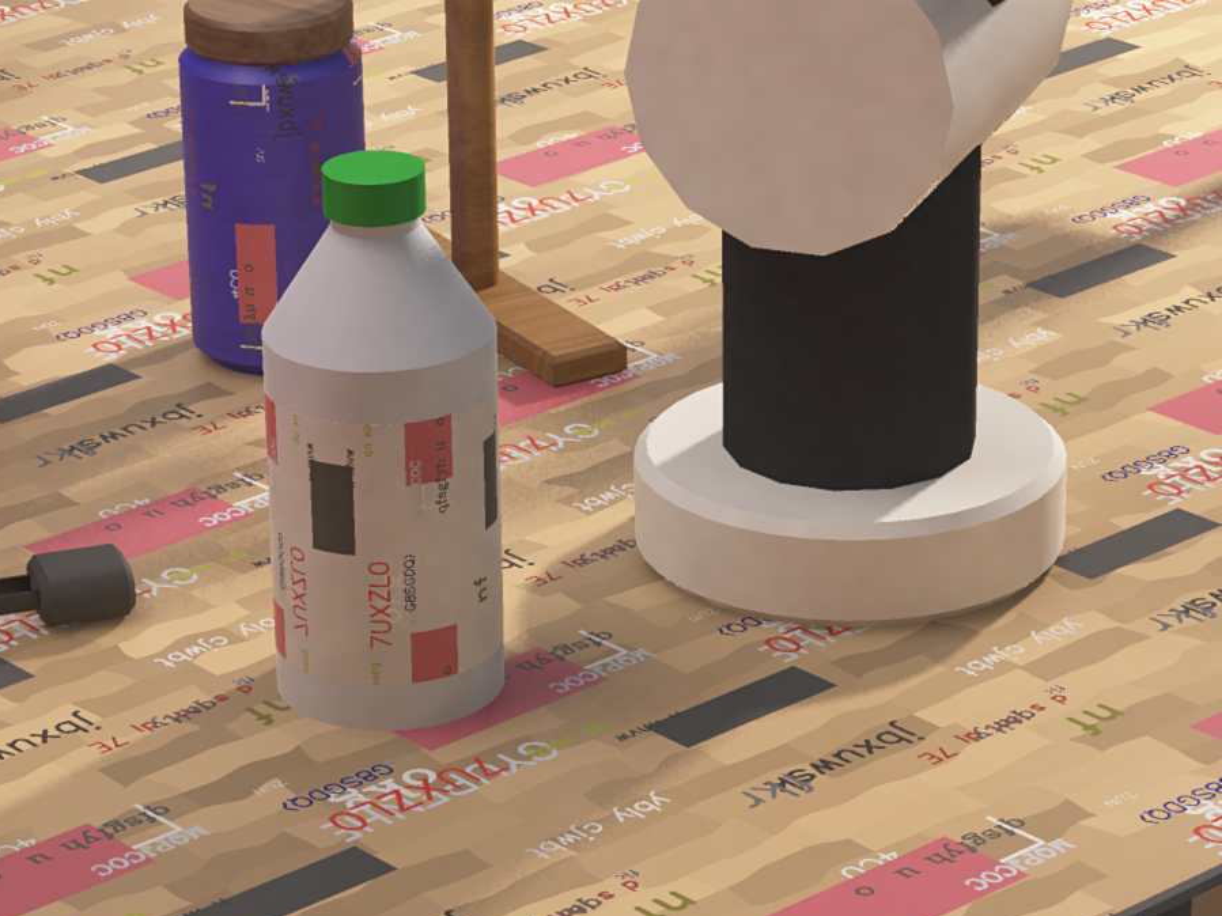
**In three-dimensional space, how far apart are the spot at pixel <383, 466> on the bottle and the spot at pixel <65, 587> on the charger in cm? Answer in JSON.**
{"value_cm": 14}

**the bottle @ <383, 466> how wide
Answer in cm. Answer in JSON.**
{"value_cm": 7}

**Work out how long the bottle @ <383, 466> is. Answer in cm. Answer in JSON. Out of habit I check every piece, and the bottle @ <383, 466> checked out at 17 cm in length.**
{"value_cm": 17}

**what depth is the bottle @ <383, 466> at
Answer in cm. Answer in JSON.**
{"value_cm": 139}

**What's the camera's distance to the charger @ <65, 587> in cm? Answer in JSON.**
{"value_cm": 149}

